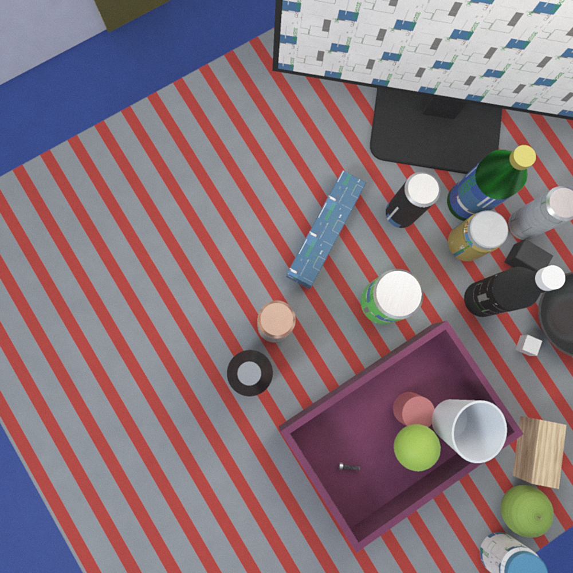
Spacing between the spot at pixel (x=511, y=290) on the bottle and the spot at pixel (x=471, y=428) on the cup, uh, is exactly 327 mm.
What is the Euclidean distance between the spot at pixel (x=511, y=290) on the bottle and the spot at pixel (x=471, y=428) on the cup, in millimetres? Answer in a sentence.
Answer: From the spot at pixel (x=511, y=290) on the bottle to the spot at pixel (x=471, y=428) on the cup it is 327 mm.
